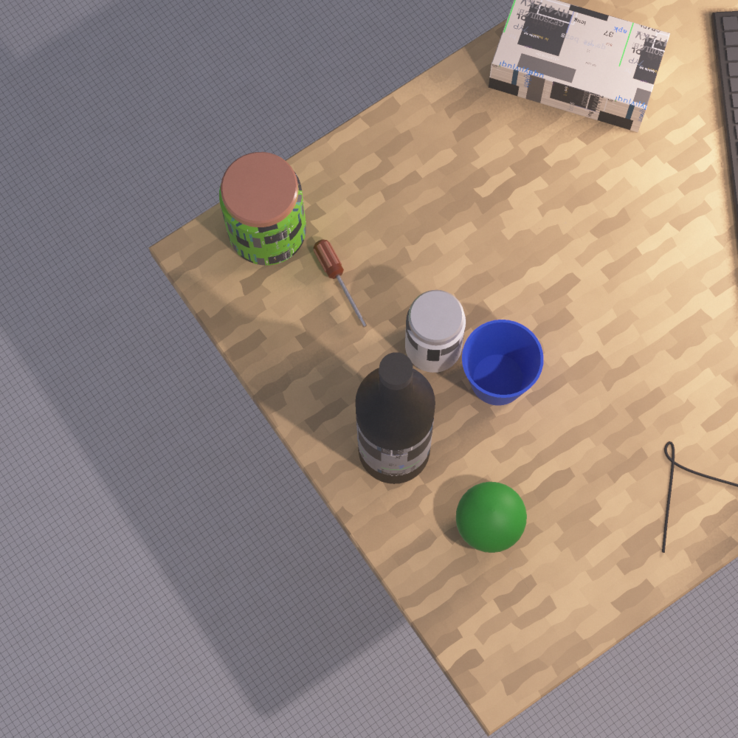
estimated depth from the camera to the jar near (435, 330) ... 1.66 meters
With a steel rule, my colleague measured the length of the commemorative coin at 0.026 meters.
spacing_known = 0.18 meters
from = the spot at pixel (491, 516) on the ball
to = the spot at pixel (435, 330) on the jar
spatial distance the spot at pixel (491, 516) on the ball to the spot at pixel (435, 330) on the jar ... 0.18 meters
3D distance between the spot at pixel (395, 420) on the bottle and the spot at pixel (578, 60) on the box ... 0.47 meters
